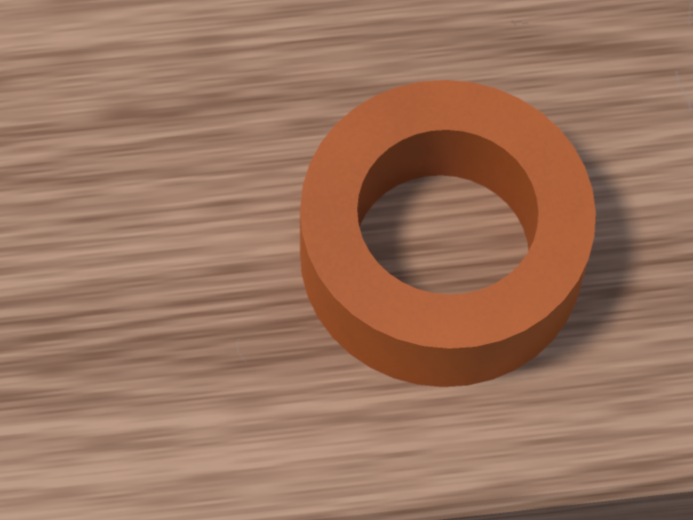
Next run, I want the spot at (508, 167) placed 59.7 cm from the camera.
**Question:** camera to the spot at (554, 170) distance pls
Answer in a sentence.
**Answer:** It's roughly 43 cm from the lens.

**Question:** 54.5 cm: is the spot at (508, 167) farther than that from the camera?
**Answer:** No.

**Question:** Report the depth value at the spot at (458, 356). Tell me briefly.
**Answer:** Approximately 42 cm.

